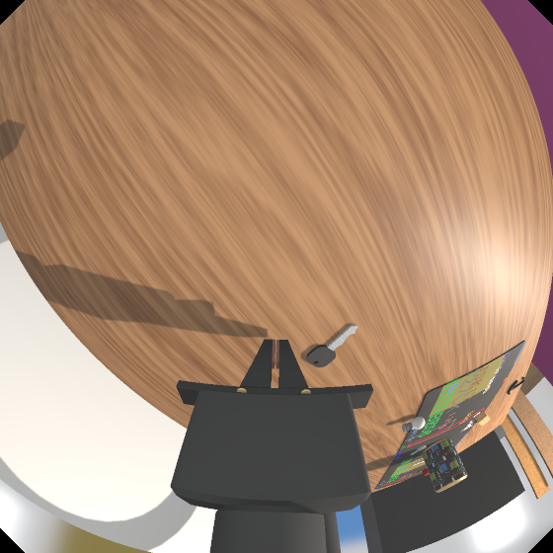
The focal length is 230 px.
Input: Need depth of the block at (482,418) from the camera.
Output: 282 mm
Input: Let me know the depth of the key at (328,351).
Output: 177 mm
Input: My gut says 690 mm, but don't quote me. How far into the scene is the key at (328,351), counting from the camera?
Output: 177 mm
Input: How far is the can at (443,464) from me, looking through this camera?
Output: 265 mm
